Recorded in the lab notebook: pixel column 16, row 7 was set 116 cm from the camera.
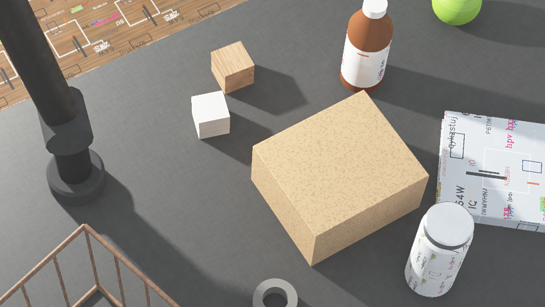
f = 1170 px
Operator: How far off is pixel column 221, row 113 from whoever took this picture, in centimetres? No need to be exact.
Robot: 154
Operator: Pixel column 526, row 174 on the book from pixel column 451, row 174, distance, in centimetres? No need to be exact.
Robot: 10
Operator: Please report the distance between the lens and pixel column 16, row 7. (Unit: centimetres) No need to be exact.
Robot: 116
